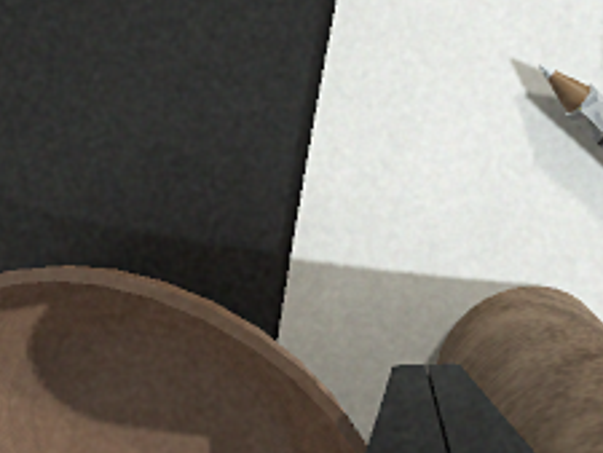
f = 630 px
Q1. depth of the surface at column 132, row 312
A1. 15.5 cm.

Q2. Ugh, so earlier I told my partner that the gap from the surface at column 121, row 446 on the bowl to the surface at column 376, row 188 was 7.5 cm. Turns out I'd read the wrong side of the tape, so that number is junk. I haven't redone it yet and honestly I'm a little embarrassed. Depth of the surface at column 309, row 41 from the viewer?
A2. 14.9 cm.

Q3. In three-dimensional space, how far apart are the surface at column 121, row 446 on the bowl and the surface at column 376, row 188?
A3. 10.6 cm.

